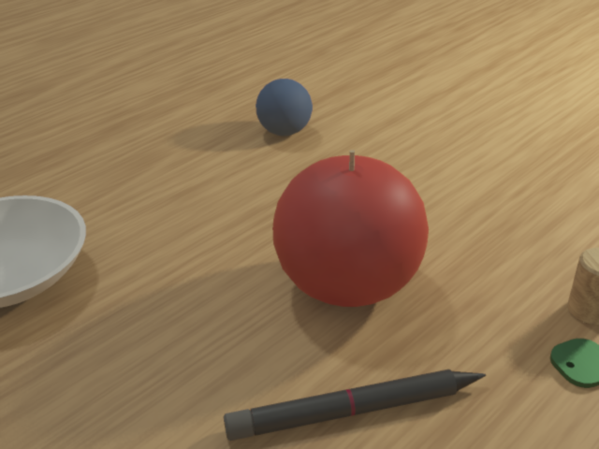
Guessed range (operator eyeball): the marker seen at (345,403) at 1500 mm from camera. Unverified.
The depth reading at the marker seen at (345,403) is 323 mm.
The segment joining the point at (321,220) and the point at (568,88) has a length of 331 mm.
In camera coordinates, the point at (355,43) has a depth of 667 mm.
